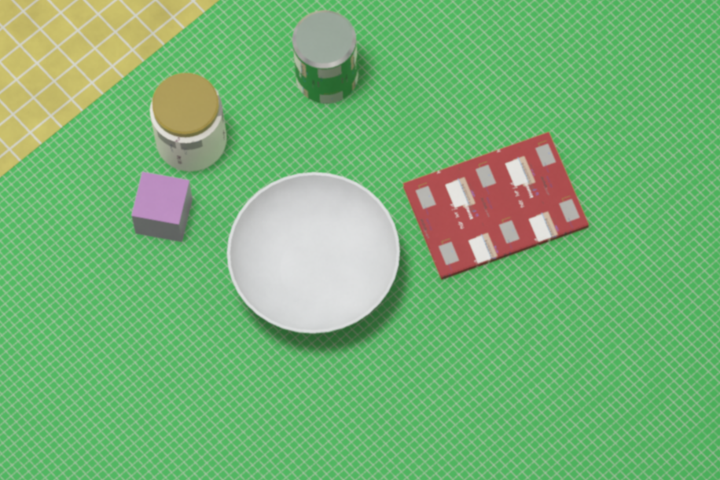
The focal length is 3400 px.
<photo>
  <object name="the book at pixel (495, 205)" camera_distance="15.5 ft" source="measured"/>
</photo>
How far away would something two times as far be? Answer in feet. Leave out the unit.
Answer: 31
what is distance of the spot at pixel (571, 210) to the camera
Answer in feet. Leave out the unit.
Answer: 15.5
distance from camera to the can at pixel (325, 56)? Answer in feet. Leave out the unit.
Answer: 15.4
